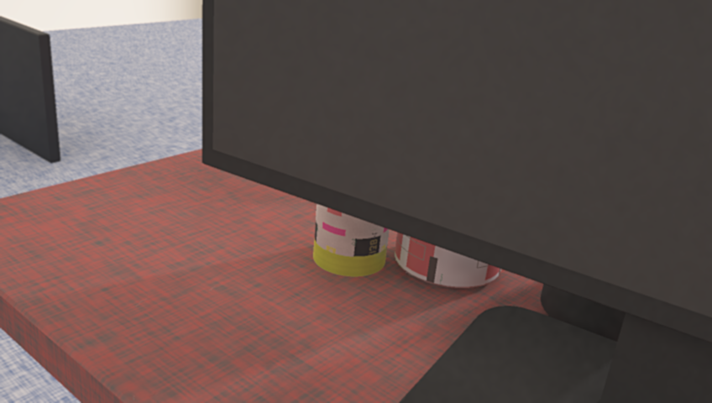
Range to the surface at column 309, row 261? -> around 47.1 cm
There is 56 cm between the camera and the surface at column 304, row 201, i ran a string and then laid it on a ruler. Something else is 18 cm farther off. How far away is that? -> 74 cm
